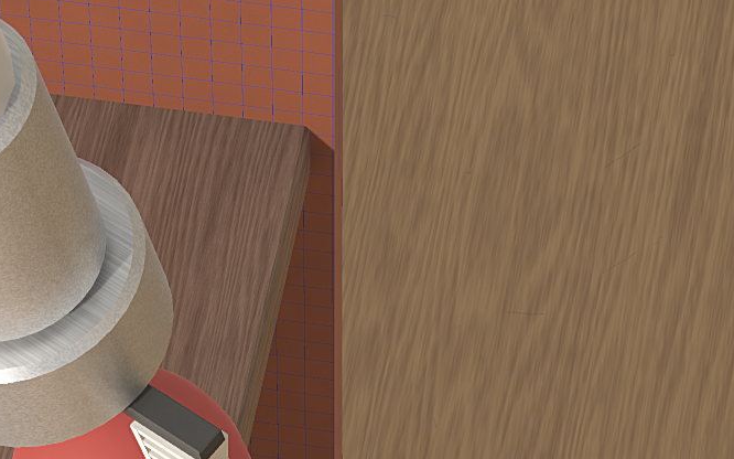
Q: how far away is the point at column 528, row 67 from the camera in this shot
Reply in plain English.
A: In camera coordinates, the point at column 528, row 67 has a depth of 276.4 cm.
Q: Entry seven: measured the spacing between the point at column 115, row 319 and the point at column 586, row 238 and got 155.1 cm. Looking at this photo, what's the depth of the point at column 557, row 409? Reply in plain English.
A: In camera coordinates, the point at column 557, row 409 has a depth of 259.5 cm.
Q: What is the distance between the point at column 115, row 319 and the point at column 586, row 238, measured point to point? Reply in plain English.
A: Between the point at column 115, row 319 and the point at column 586, row 238, the distance is 155.1 cm.
